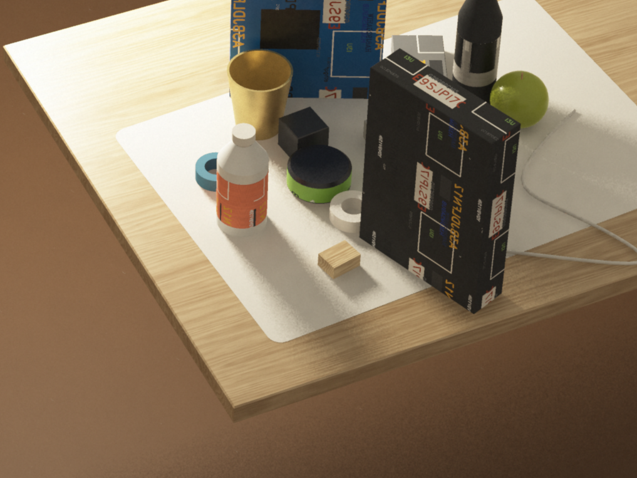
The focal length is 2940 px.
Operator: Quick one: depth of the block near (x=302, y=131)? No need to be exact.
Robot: The block near (x=302, y=131) sits about 3.9 m away.
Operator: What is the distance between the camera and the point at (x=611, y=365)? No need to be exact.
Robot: It's 4.5 m away.
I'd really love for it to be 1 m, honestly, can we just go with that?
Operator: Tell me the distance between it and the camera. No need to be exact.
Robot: 4.5 m from the camera.
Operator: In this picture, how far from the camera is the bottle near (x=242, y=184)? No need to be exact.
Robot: Somewhere near 3.7 m.
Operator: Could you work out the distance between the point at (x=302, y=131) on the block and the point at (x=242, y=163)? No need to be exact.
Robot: Somewhere around 0.2 m.
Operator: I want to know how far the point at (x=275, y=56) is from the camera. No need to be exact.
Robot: It's about 3.9 m away.
